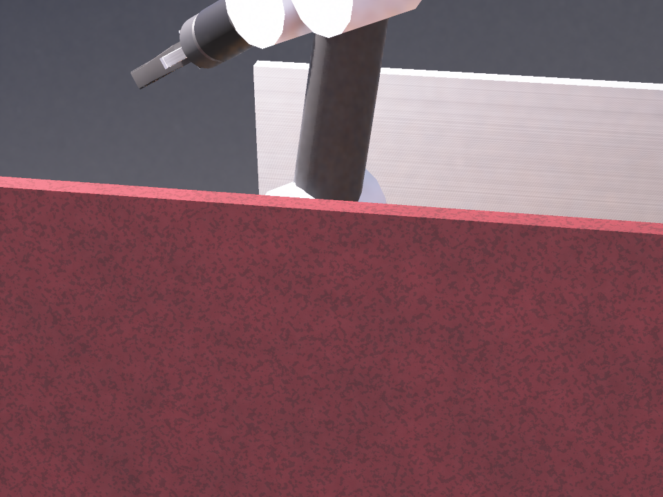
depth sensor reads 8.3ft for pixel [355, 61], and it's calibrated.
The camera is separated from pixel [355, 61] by 8.3ft.
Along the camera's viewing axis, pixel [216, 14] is 8.8ft out.
